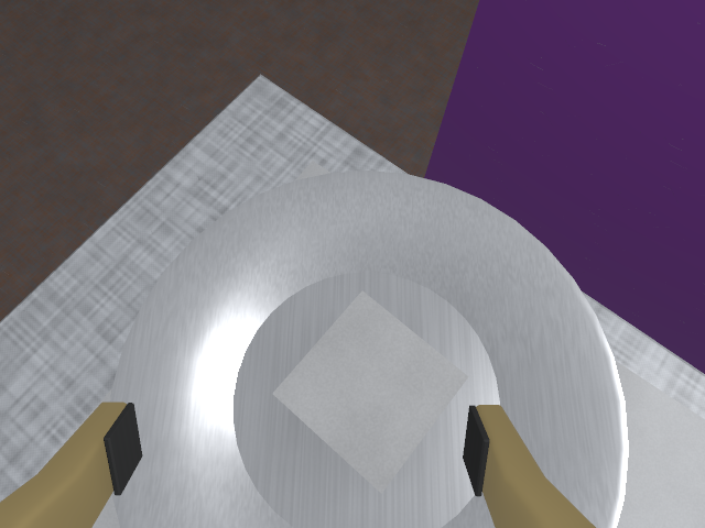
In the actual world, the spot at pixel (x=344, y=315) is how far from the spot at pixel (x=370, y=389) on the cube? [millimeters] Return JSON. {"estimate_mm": 23}
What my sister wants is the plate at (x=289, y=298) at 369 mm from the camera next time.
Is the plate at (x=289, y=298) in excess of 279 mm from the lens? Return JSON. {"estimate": false}
